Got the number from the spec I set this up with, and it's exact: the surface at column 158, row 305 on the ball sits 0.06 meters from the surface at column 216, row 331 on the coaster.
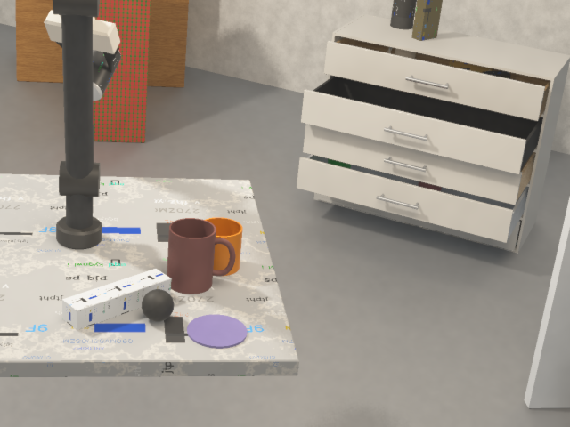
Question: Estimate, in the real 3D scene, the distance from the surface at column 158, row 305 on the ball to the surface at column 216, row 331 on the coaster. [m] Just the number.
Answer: 0.06

